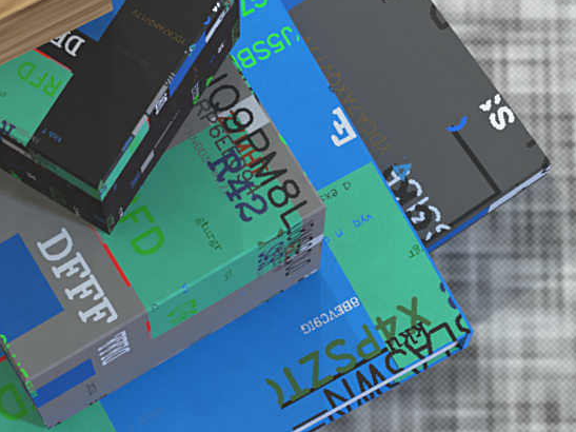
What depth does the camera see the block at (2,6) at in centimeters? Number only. 61.8
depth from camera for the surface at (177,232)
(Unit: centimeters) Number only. 69
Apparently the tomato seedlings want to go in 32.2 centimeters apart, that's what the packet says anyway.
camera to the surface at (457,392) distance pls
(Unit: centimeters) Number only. 80.1
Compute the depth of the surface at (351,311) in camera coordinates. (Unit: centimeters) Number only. 76.6
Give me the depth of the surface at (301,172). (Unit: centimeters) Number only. 69.4
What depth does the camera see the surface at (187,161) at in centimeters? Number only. 69.5
